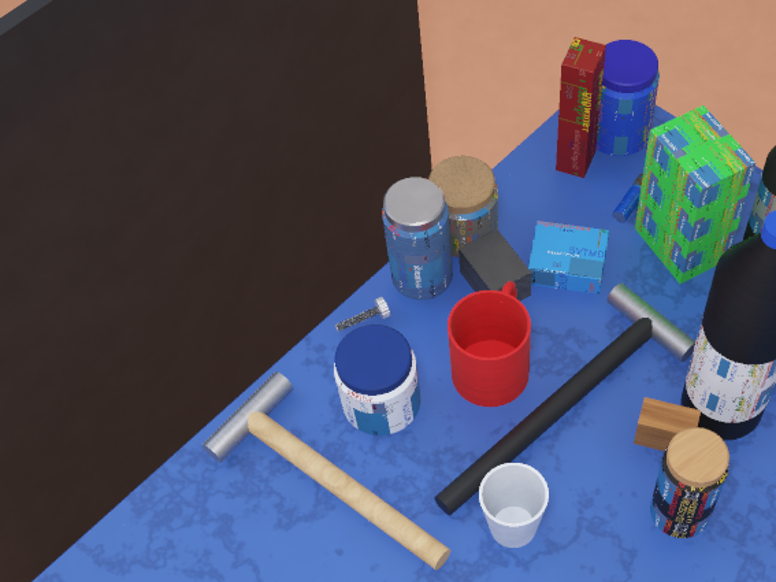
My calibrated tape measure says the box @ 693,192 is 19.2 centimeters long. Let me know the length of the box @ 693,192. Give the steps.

Physical size: about 19.2 cm (from the question)
There's nothing to calculate: the length is 19.2 cm.
